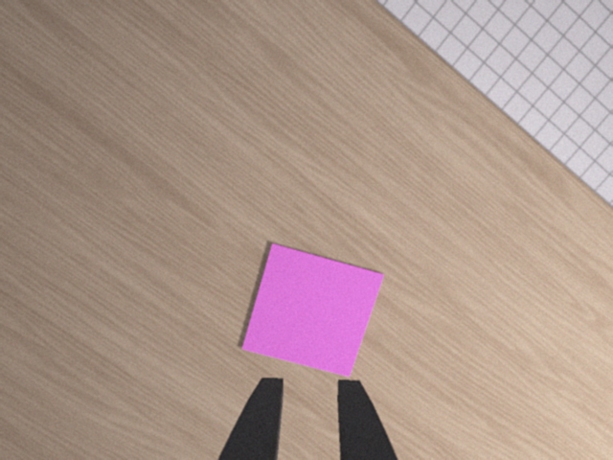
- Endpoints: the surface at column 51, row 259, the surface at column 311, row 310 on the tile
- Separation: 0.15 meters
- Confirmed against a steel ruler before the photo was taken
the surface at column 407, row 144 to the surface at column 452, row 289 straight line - 0.09 meters
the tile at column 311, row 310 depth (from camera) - 0.29 meters
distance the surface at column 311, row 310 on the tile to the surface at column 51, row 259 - 0.15 meters
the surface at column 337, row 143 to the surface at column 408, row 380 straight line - 0.15 meters
